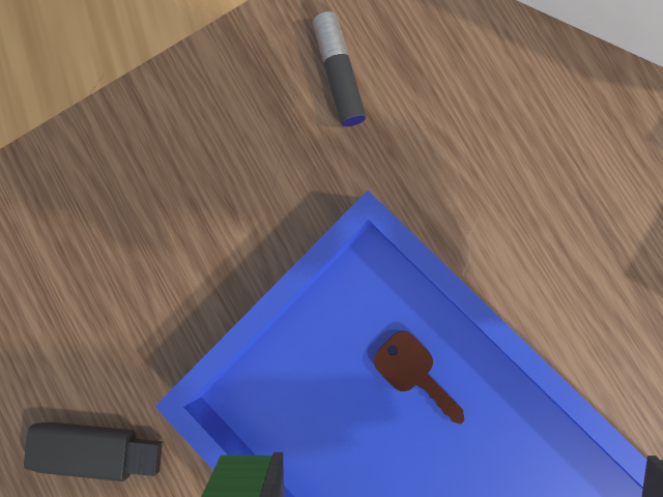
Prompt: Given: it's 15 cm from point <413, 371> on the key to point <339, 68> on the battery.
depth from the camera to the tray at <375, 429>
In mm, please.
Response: 242 mm

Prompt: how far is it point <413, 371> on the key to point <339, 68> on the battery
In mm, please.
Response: 150 mm

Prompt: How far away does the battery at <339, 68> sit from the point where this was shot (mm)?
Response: 247 mm

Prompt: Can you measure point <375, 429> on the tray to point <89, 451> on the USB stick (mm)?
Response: 139 mm

